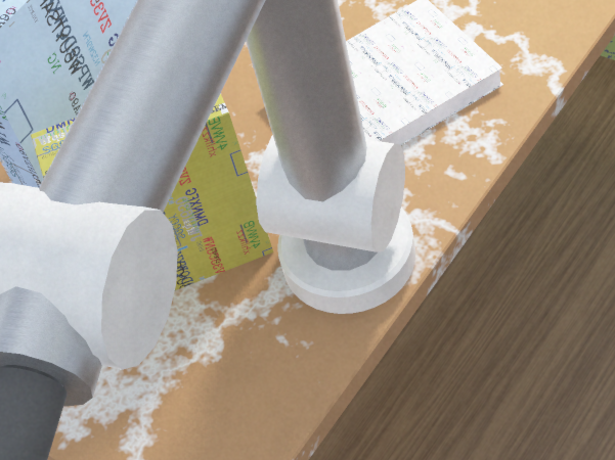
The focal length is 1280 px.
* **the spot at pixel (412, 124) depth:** 126.7 cm
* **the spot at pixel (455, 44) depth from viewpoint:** 131.2 cm
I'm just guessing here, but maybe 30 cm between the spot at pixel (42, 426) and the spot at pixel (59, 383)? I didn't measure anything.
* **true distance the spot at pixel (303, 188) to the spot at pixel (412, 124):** 23.7 cm
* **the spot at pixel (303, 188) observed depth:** 106.7 cm
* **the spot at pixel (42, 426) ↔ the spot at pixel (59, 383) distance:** 2.8 cm
